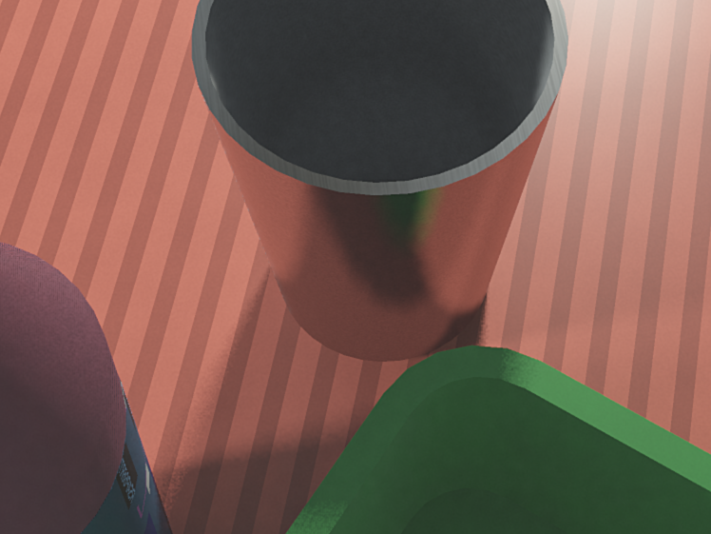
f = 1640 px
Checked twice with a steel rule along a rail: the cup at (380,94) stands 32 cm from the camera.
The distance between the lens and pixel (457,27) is 29.9 cm.
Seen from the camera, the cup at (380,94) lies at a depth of 32 cm.
